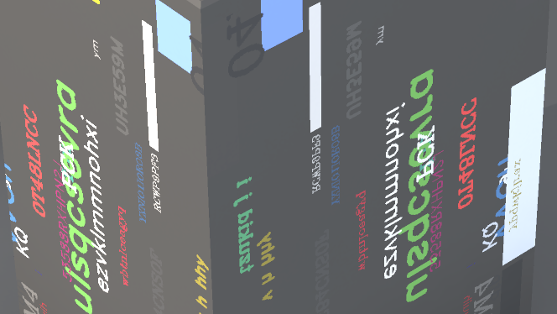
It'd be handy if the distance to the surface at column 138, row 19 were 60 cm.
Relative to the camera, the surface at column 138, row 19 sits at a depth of 44 cm.
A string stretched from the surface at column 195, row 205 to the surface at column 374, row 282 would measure 5 cm.
